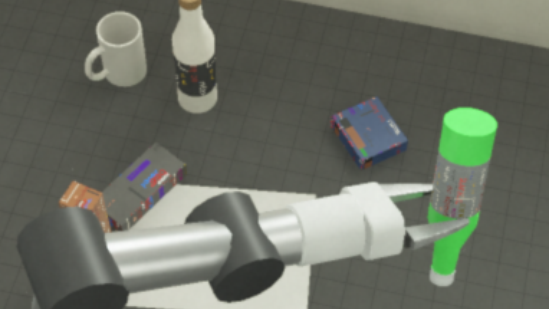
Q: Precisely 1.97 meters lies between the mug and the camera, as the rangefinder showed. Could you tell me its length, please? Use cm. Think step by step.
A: Depth ≈ 197.0 cm (from the question)
Opposite edges: (115, 13), (115, 84)
Size in pixels = 84 − 13 = 71 px
Focal length ≈ 1140 px
True size = depth × size in pixels ÷ focal length = 197.0 × 71 ÷ 1140 = 12.3 cm
